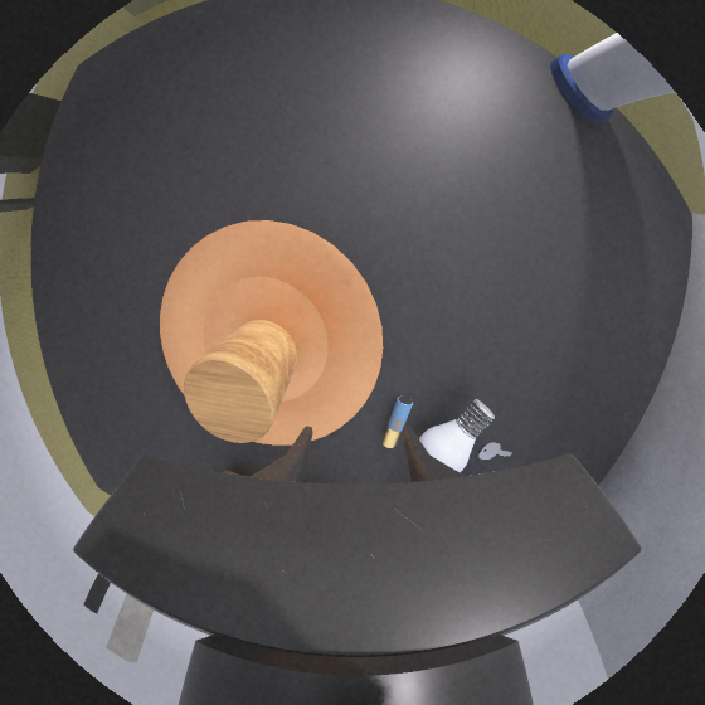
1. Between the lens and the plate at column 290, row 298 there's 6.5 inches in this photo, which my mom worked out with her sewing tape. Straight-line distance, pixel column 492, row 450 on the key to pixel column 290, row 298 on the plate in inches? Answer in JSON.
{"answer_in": 9.2}
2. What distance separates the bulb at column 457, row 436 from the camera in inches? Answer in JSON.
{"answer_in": 6.9}
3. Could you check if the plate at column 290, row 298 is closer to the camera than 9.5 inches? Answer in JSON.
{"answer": true}
